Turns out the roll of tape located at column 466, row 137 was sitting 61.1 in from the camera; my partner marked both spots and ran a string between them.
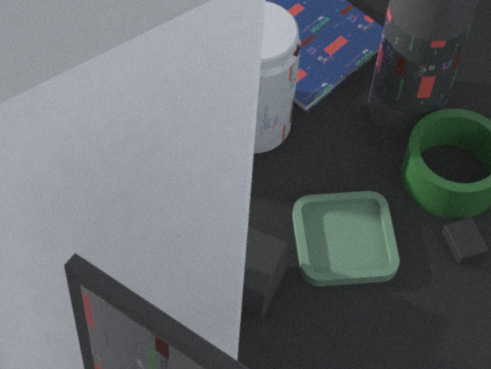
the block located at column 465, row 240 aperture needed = 1.7 in
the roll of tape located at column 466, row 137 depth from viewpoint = 61.1 in
